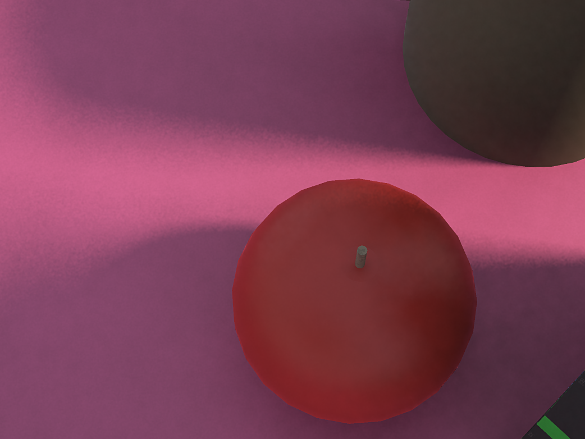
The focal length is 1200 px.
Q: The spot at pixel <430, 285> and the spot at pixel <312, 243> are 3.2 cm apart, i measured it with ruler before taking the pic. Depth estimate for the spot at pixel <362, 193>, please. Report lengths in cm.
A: In camera coordinates, the spot at pixel <362, 193> has a depth of 31.8 cm.
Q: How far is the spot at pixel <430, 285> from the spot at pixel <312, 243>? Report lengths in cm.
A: Between the spot at pixel <430, 285> and the spot at pixel <312, 243>, the distance is 3.2 cm.
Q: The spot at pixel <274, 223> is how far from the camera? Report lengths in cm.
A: The distance between the lens and the spot at pixel <274, 223> is 32 cm.
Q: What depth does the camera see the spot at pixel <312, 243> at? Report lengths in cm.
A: Seen from the camera, the spot at pixel <312, 243> lies at a depth of 30.8 cm.
